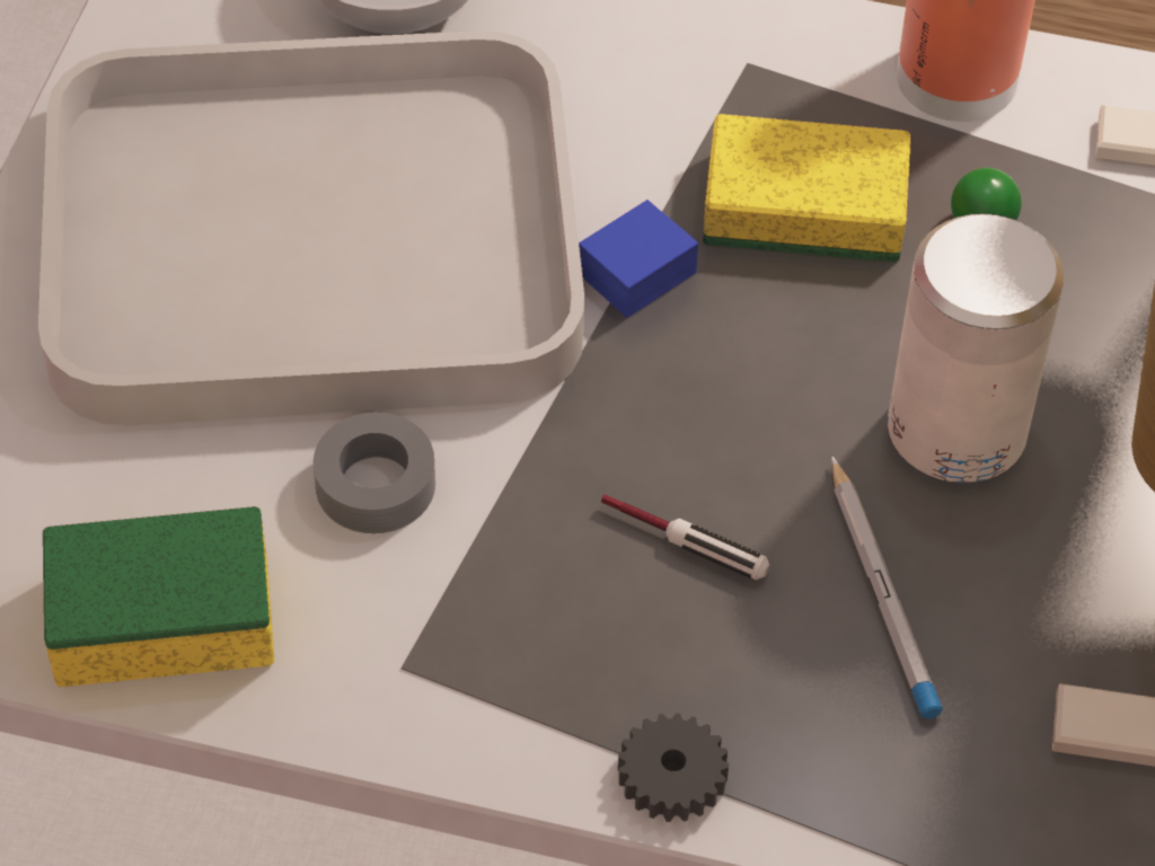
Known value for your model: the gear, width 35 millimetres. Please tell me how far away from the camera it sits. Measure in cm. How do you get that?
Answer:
True span ≈ 3.5 cm (your figure)
Edges: (618, 767), (728, 767)
Apparent span = 728 - 618 = 110 px
Focal length ≈ 2780 px
Depth = focal length × true span / apparent span = 2780 × 3.5 / 110 = 88.5 cm
